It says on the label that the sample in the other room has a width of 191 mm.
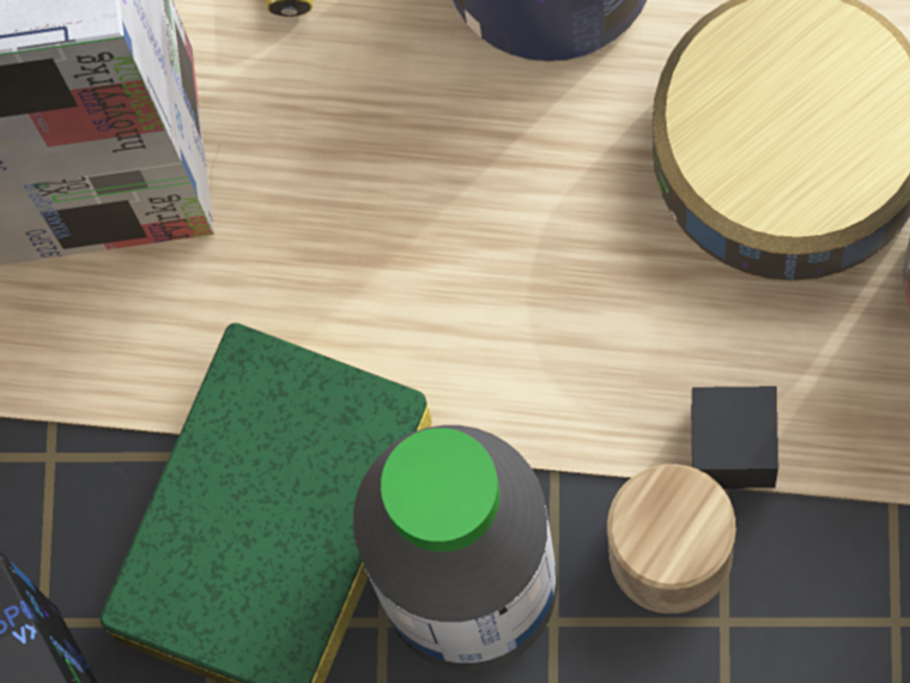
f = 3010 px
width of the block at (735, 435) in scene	25 mm.
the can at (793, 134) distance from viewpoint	894 mm.
